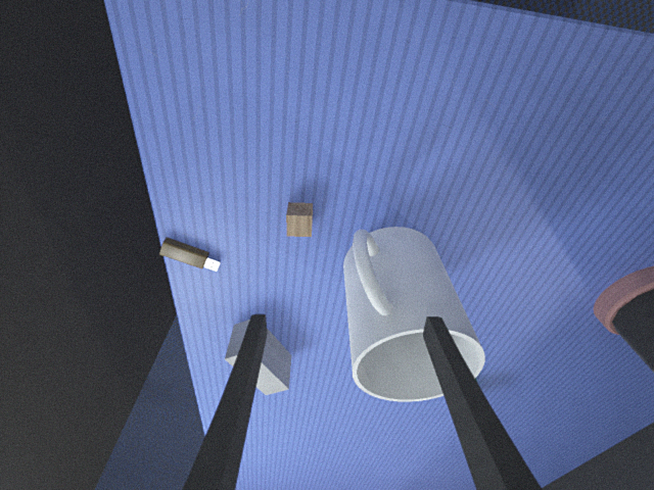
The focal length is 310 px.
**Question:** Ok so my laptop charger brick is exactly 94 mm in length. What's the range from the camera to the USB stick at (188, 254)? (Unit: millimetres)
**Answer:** 280

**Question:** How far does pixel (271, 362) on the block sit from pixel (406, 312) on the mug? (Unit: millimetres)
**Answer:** 198

